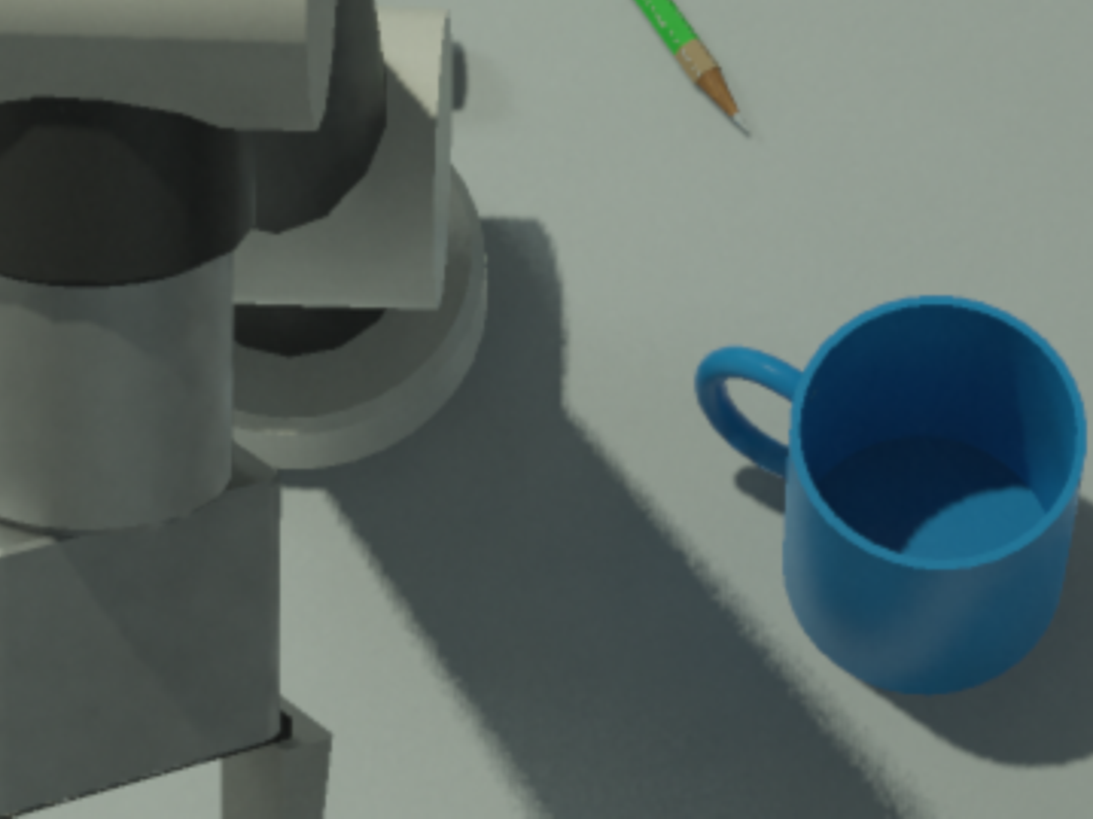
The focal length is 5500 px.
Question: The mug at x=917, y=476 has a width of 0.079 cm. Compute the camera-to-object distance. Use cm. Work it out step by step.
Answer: 0.079 cm can't be right, so I'll go by the picture.
Actual span ~ 10.1 cm
Opposite edges: (783, 546), (1083, 409)
Apparent span = sqrt((1083 - 783)**2 + (546 - 409)**2) = 330 px
Distance from the camera = focal length * actual span / apparent span = 5500 * 10.1 / 330 = 168.3 cm
